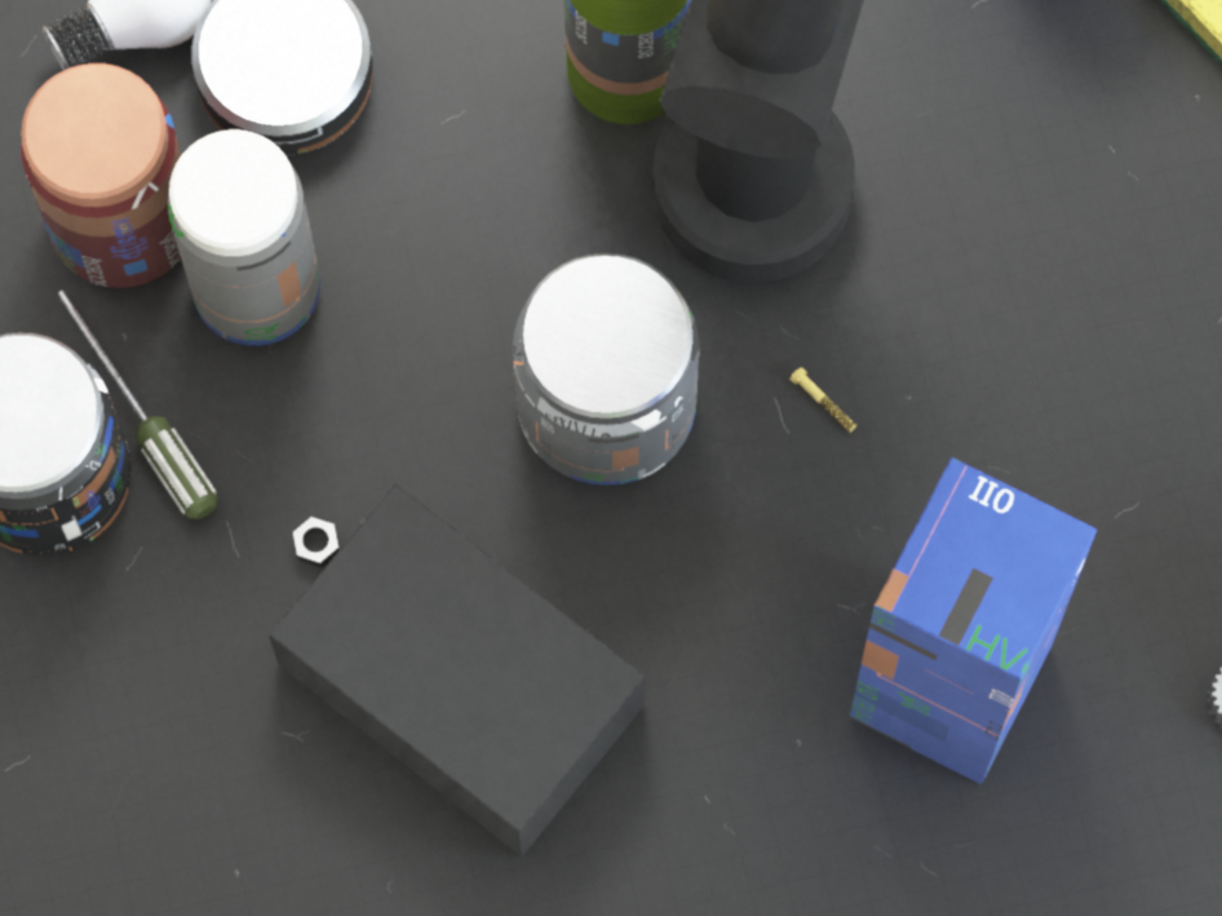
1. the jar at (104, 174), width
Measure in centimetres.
7
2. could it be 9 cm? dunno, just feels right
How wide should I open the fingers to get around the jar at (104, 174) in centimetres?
7
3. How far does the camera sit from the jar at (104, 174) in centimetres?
196
